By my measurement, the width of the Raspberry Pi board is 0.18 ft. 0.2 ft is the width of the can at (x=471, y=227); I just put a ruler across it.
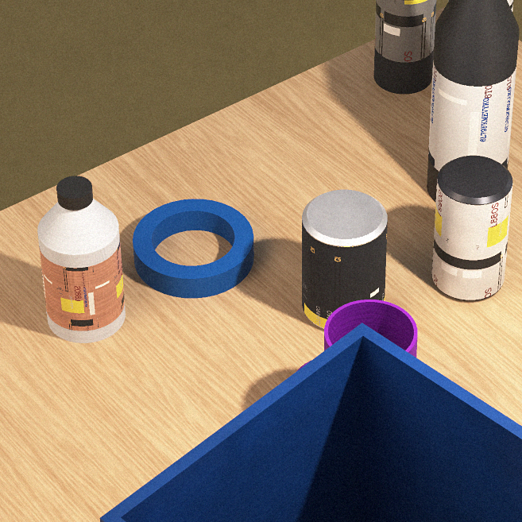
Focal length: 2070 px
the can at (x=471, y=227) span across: 0.2 ft.
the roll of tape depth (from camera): 5.8 ft.
